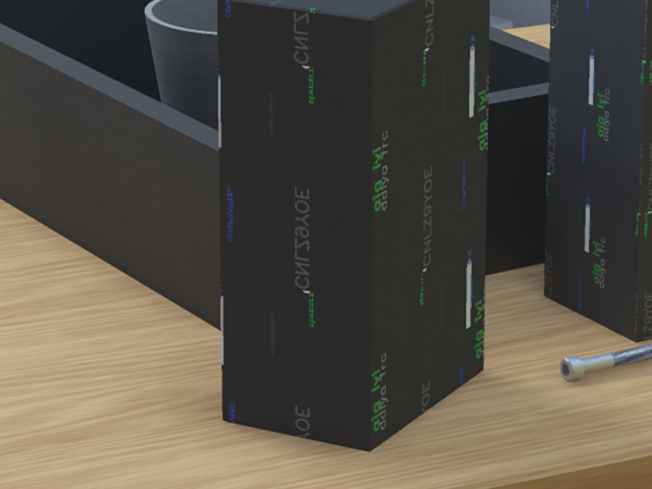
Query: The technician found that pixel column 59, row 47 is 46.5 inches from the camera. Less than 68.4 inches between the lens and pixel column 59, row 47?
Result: yes
